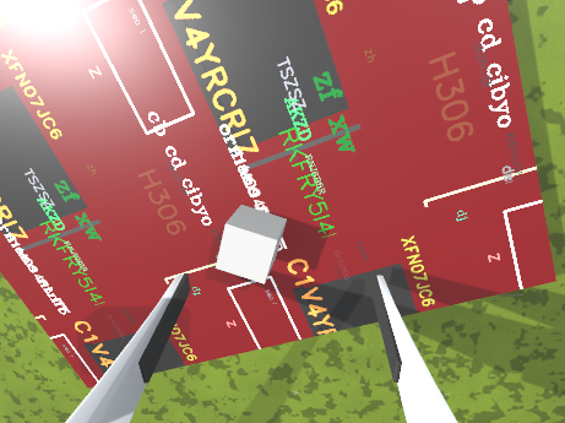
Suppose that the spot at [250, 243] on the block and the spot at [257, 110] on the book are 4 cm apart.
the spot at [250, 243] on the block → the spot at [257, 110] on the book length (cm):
4
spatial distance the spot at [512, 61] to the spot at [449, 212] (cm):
4.5
